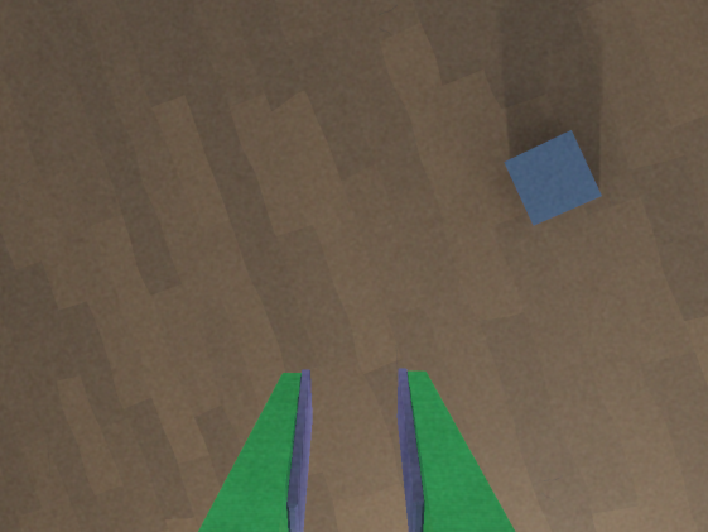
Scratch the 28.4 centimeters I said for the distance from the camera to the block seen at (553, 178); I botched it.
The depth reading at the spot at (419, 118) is 44 centimeters.
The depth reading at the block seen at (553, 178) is 37.9 centimeters.
